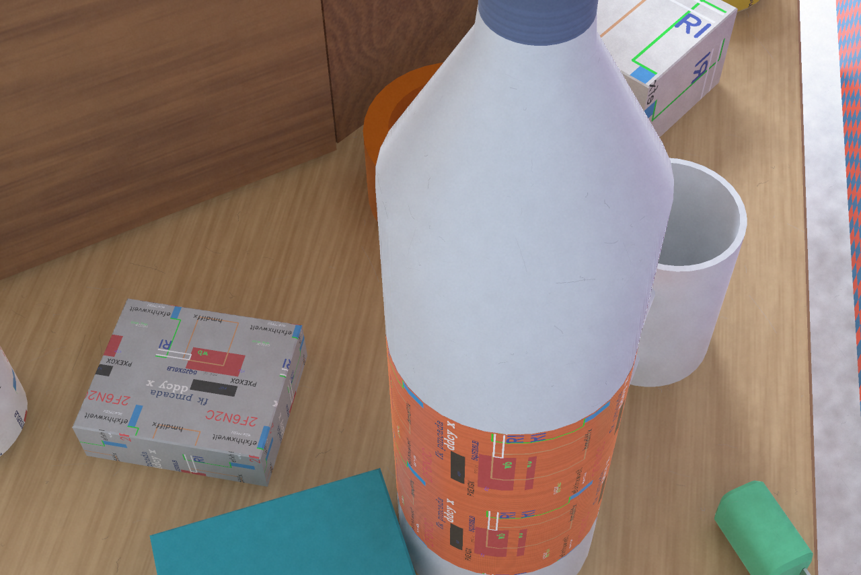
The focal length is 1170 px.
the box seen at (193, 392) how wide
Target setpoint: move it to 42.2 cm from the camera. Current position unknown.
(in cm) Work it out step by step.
Depth: about 55.0 cm
Opposite edges: (95, 373), (291, 407)
Size in the image = sqrt((291 - 95)^2 + (407 - 373)^2) = 199 px
Actual size = depth * size in the image / focal length = 55.0 * 199 / 1170 = 9.4 cm
